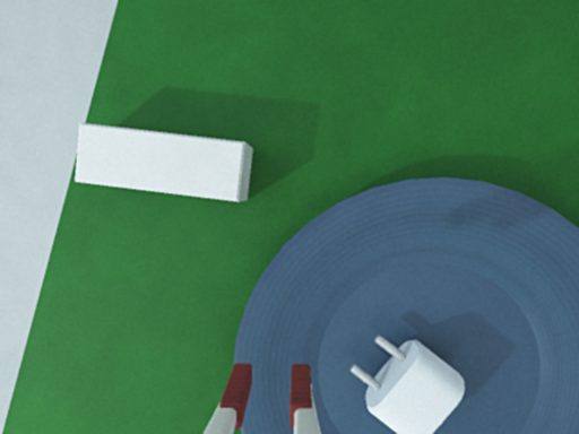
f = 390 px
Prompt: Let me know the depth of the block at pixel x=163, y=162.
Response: 17.9 cm.

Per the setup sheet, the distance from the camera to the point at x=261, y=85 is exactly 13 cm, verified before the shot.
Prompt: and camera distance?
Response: 13 cm.

